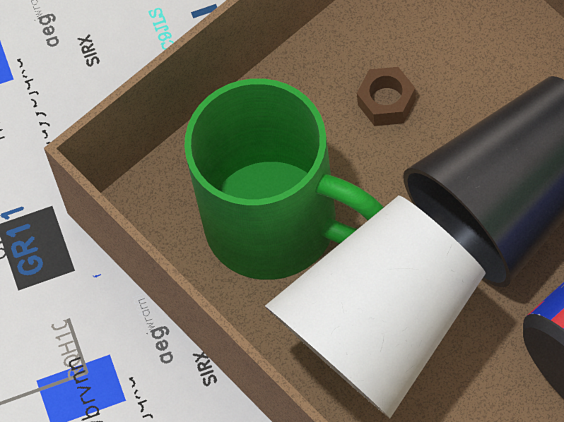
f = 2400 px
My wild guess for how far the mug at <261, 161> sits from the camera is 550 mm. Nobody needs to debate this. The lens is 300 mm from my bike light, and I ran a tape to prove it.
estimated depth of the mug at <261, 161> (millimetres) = 1201
